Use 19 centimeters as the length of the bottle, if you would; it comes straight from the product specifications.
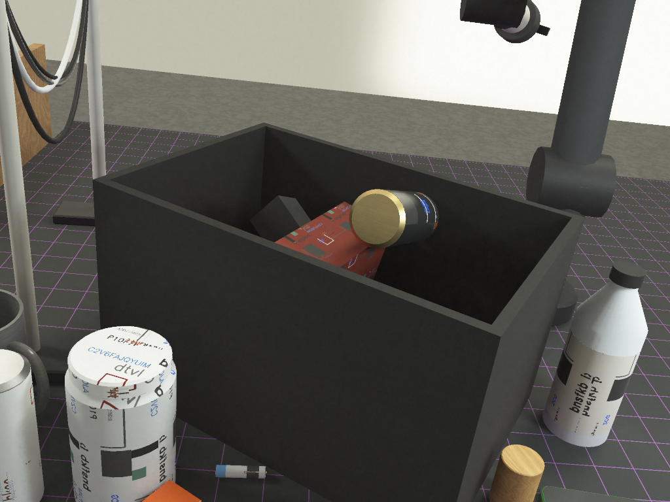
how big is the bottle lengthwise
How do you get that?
Real size ≈ 19.0 cm (from the question)
Answer: 19.0 cm
